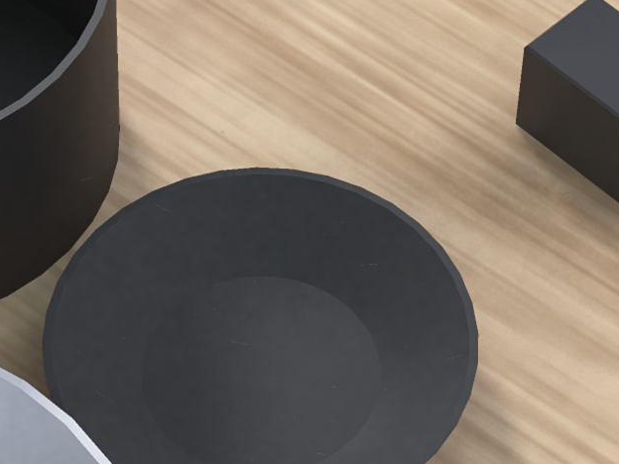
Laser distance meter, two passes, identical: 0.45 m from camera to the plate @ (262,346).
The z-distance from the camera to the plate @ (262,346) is 0.45 m.
